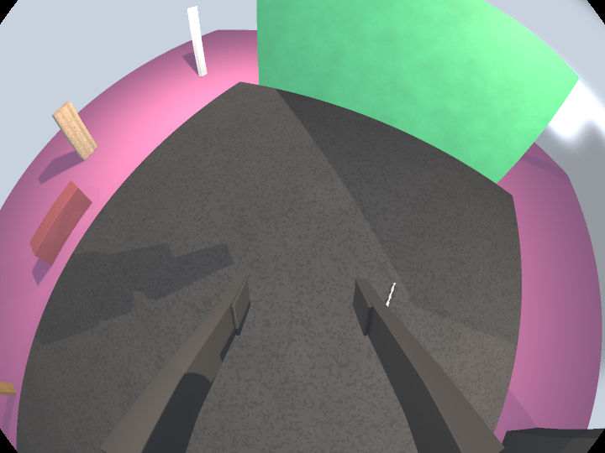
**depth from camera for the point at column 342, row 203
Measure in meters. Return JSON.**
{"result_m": 0.354}

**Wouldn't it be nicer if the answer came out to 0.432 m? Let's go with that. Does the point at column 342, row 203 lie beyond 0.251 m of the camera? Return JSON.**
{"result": true}

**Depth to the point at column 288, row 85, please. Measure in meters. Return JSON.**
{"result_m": 0.618}

